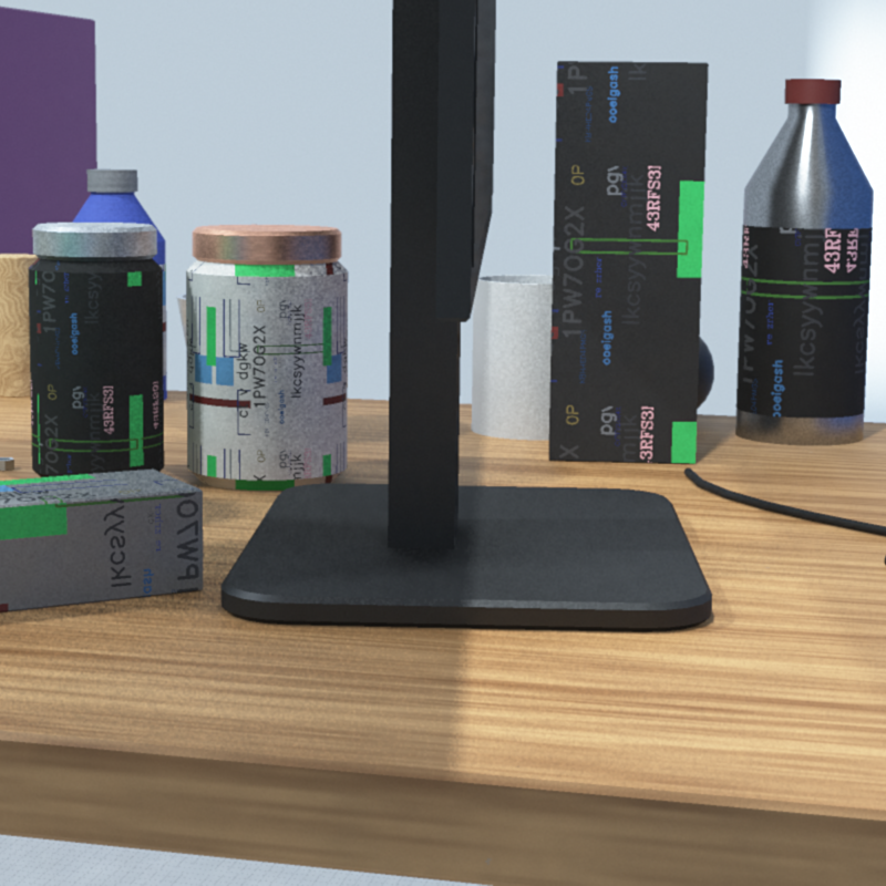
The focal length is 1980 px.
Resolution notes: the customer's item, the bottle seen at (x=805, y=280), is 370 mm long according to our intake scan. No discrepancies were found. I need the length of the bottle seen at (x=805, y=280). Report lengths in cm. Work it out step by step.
Actual span = 37.0 cm (as stated)
So the length is 37.0 cm.
